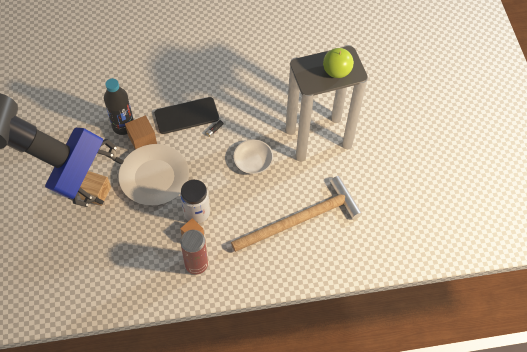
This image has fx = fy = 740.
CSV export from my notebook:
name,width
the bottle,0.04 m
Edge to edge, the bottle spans 0.04 m.
